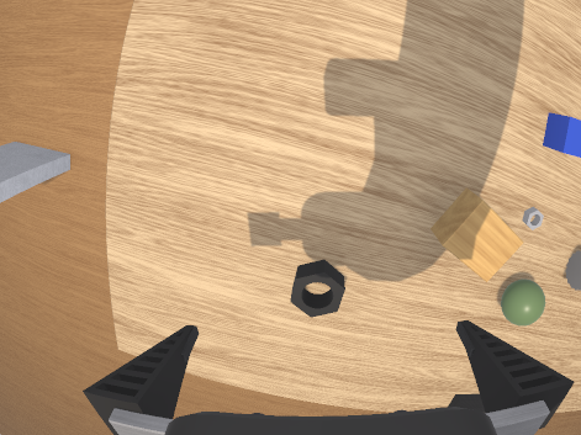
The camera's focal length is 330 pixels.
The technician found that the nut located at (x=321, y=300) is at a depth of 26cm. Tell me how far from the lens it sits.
26cm
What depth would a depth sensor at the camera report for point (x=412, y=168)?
22.3cm
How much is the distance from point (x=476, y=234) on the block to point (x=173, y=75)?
24.2cm
